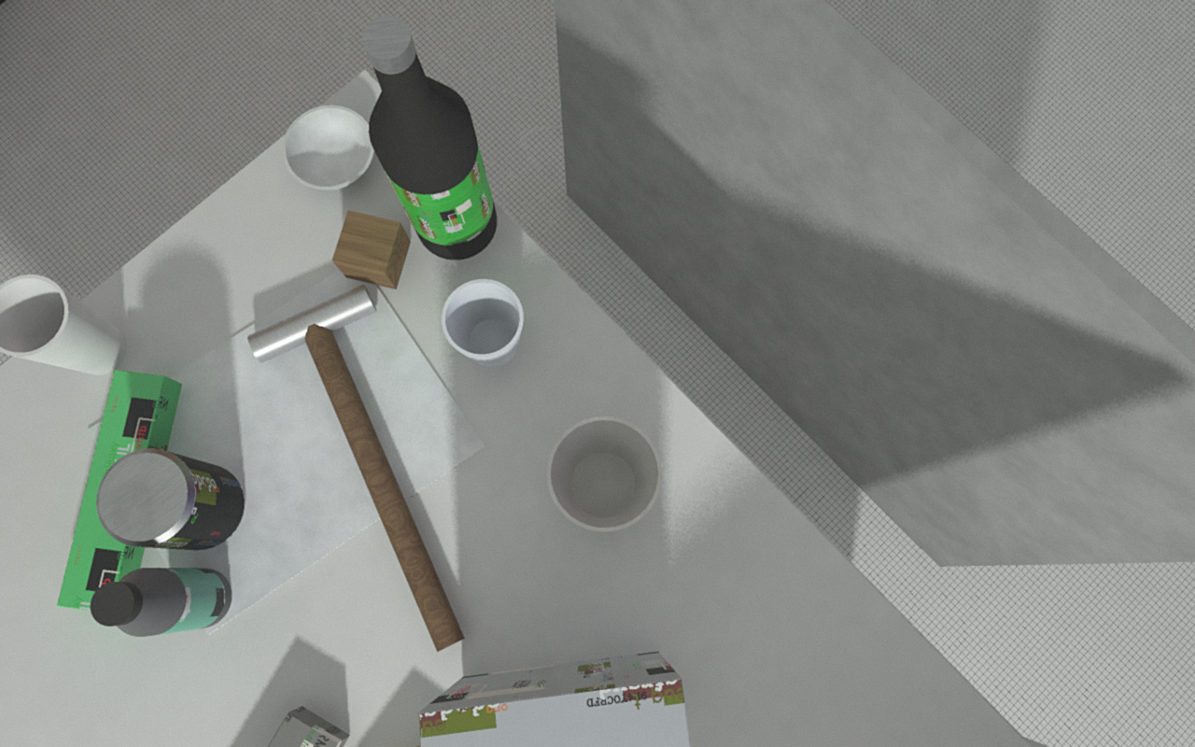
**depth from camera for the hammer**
Close to 30.8 in.

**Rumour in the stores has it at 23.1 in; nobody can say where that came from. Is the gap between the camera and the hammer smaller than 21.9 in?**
No.

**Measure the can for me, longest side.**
Around 4.6 in long.

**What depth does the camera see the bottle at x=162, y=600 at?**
Roughly 26.1 in.

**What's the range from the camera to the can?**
Looks like 27 in.

